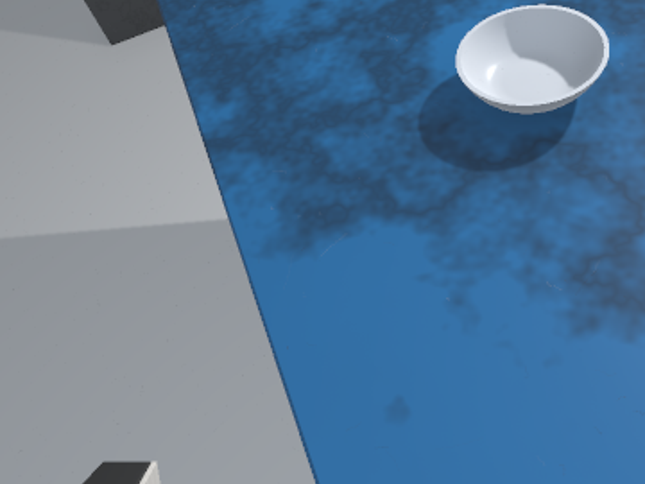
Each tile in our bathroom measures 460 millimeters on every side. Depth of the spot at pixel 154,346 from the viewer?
~1452 millimeters
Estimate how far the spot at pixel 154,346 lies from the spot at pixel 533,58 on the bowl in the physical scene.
~1146 millimeters
